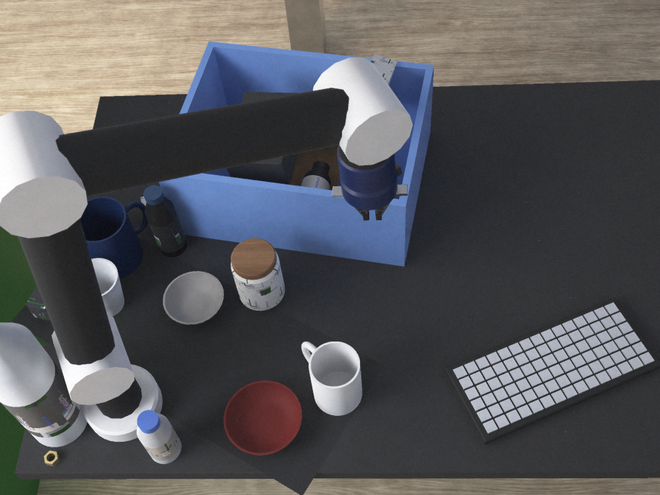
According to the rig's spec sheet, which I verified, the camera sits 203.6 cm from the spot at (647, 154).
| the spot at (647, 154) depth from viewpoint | 203.6 cm |
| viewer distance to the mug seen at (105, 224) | 195.5 cm |
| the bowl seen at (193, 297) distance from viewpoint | 188.9 cm |
